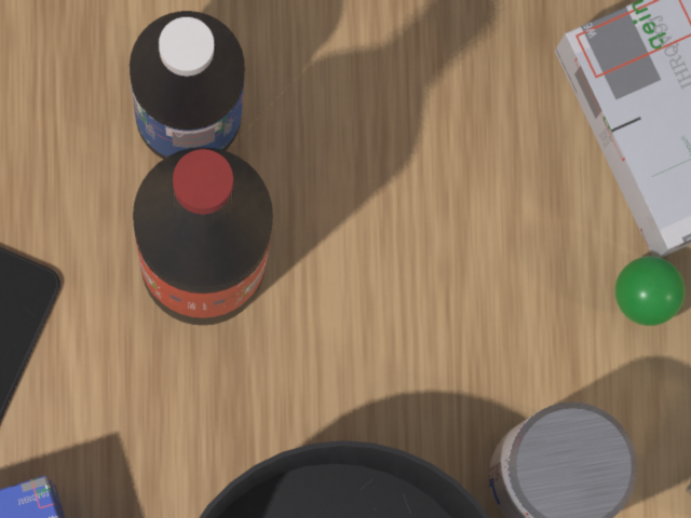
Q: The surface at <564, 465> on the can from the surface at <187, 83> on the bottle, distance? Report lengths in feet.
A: 1
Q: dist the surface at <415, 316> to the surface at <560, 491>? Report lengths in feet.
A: 0.6
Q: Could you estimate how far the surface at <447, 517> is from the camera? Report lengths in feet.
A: 5.1
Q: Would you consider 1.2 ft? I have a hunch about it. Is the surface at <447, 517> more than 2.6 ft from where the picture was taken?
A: Yes
